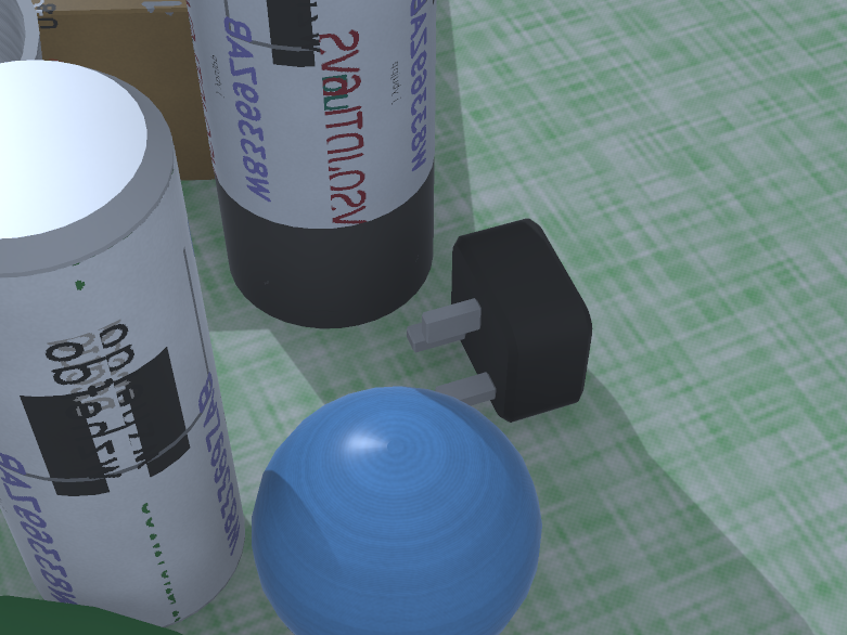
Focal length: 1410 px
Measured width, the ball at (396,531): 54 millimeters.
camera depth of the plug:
303 millimeters
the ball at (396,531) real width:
54 millimeters
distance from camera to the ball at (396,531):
249 millimeters
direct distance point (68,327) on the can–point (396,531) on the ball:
68 millimeters
